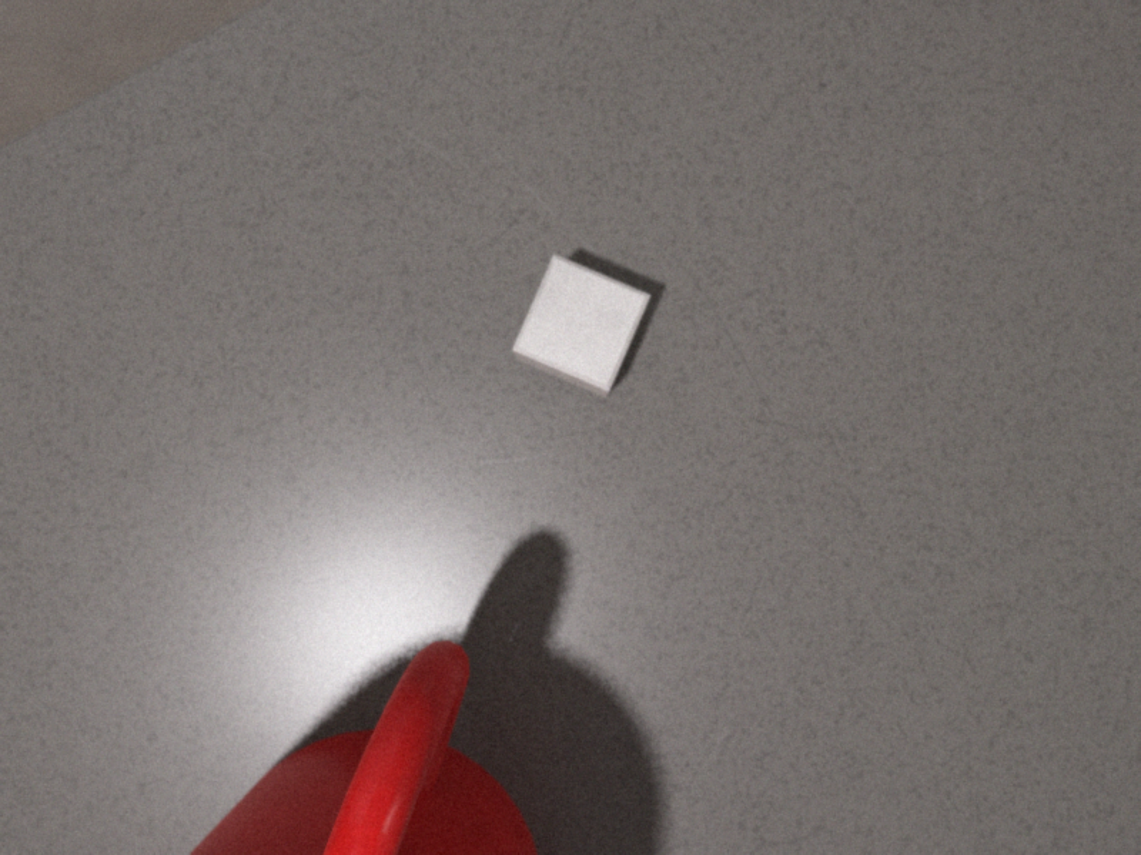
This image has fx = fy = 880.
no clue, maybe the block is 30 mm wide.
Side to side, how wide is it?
23 mm
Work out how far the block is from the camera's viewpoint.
194 mm
